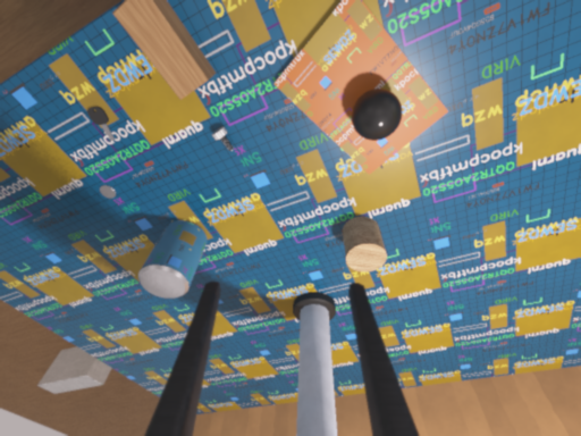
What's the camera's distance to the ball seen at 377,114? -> about 31.5 cm
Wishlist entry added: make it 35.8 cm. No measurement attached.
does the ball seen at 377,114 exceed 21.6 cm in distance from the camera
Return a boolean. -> true
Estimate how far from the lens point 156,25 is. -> about 29.9 cm
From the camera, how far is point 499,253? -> about 51.4 cm
